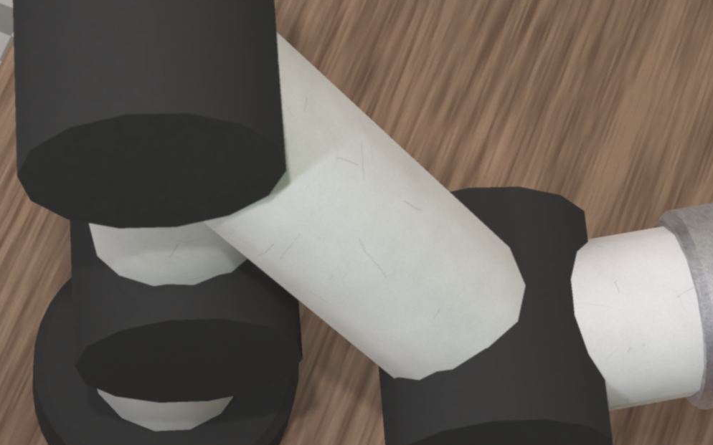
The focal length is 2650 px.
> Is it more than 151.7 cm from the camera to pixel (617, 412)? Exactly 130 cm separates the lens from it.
No.
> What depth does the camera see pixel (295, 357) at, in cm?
Approx. 111.1 cm.
